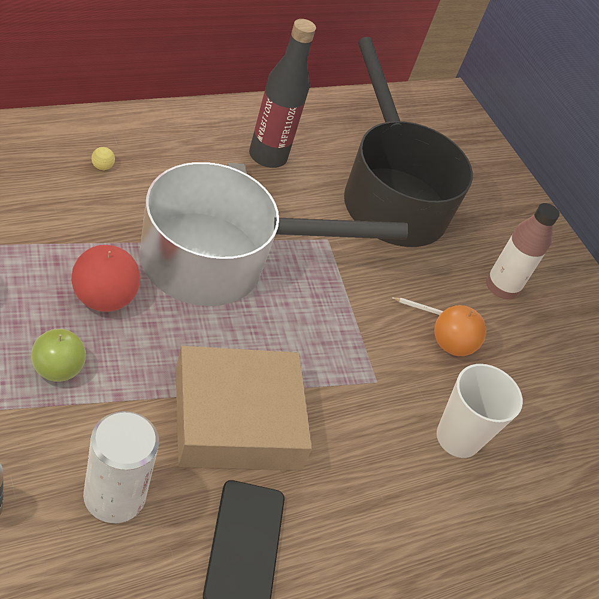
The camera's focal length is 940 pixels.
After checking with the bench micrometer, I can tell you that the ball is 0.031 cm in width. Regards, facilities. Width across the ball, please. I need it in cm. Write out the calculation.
0.031 cm can't be right, so I'll go by the picture.
Depth ≈ 129.7 cm
Endpoints: (91, 158), (114, 158)
Size in pixels = 114 - 91 = 23 px
Physical size = depth × size in pixels / focal length = 129.7 × 23 / 940 = 3.2 cm
